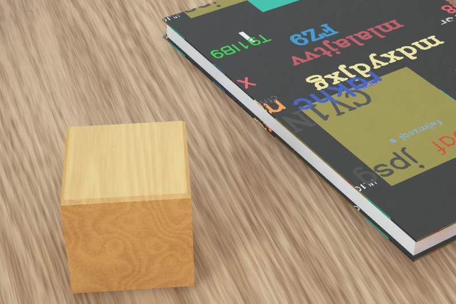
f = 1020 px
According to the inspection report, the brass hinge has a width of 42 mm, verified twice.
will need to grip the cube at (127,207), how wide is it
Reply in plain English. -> It measures about 44 mm.
